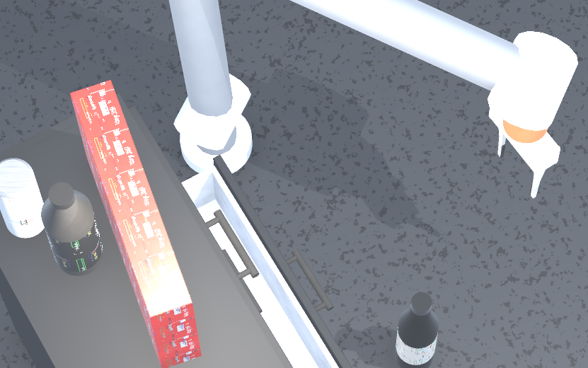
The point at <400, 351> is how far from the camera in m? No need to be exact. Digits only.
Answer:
2.9
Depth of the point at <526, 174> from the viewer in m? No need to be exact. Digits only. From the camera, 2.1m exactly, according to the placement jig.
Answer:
2.1
